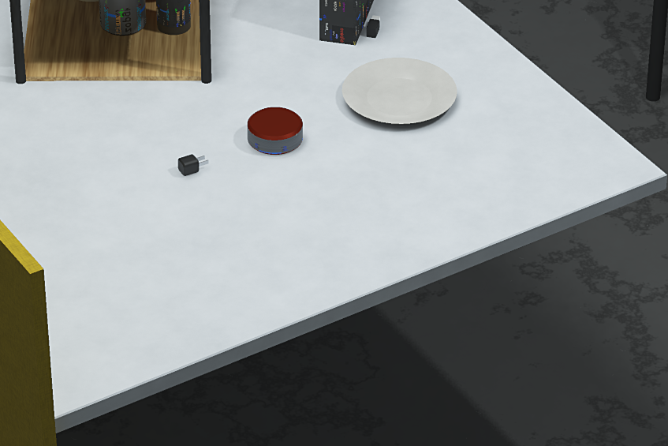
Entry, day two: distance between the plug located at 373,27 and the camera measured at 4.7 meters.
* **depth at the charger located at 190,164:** 4.4 meters.
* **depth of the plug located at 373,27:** 4.7 meters.
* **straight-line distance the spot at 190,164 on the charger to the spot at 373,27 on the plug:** 0.5 meters.
